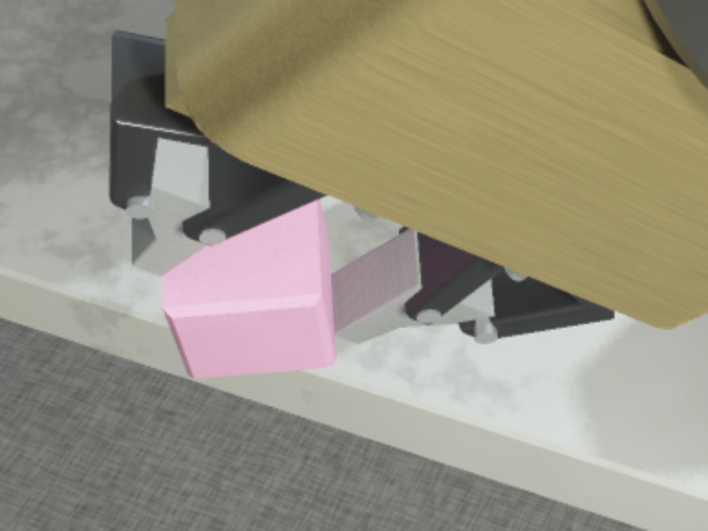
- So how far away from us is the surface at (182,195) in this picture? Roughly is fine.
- about 29 cm
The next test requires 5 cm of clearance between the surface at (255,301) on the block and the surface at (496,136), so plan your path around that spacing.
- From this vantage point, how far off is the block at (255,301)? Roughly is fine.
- about 31 cm
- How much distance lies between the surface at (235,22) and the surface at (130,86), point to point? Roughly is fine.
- about 3 cm
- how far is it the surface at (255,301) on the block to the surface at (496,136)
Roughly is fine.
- about 7 cm
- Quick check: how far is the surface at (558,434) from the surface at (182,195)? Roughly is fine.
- about 37 cm
